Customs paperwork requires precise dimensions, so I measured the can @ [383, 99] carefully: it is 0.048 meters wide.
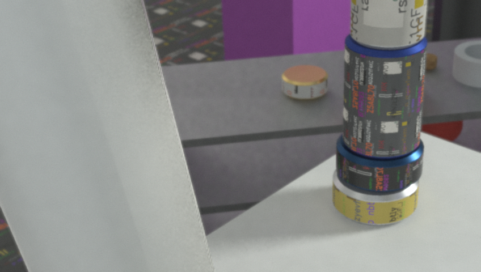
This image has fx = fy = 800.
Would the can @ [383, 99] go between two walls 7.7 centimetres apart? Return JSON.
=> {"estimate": true}
